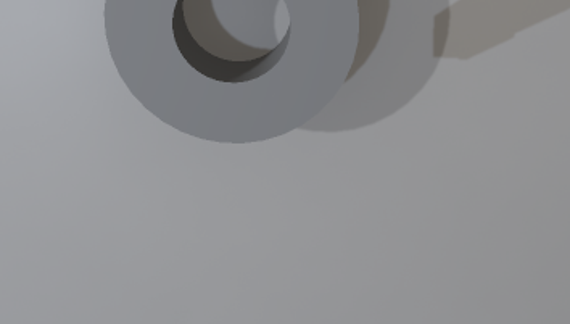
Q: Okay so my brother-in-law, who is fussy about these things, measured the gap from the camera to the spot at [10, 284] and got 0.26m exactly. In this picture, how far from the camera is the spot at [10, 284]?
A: 0.26m
